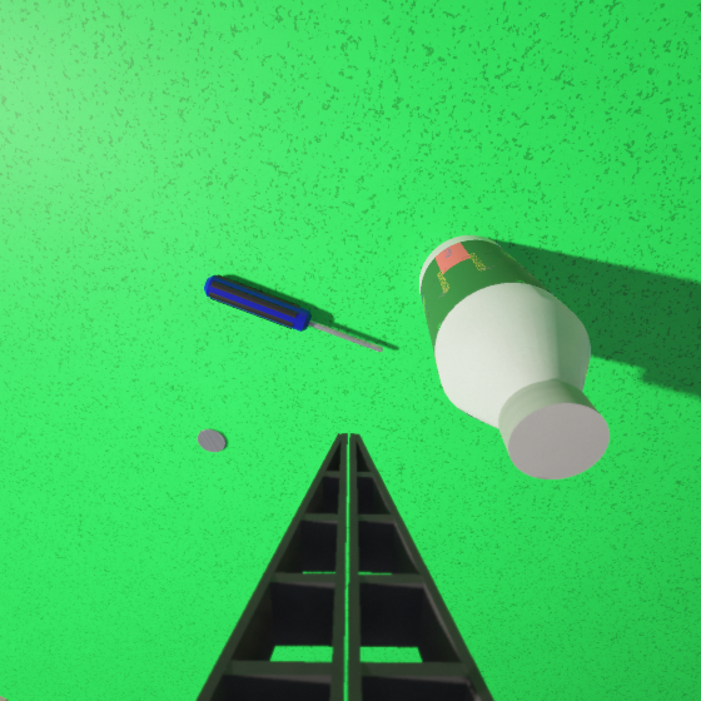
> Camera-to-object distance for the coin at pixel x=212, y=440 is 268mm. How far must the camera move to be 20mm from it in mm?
248
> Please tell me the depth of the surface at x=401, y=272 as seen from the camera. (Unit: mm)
211
